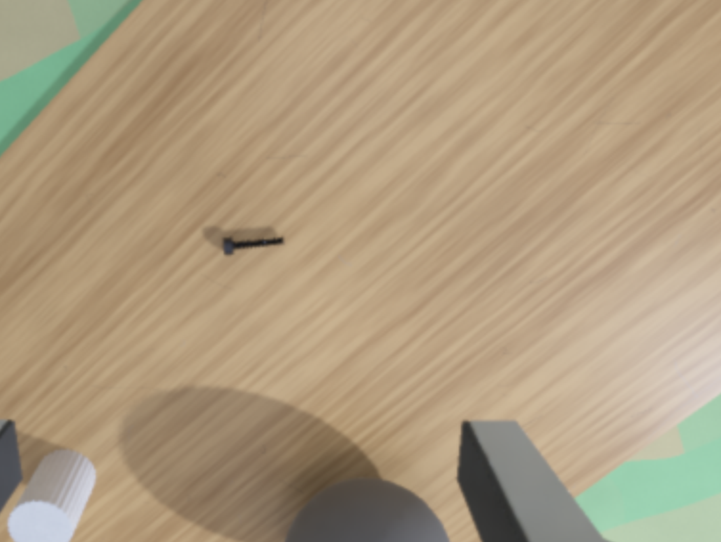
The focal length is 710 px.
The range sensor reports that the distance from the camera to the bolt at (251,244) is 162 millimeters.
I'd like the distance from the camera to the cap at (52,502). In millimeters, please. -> That's 156 millimeters.
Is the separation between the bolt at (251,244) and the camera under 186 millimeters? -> yes
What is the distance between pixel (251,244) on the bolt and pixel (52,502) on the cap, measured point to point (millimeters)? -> It comes to 76 millimeters.
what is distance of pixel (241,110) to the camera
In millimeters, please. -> It's 156 millimeters away.
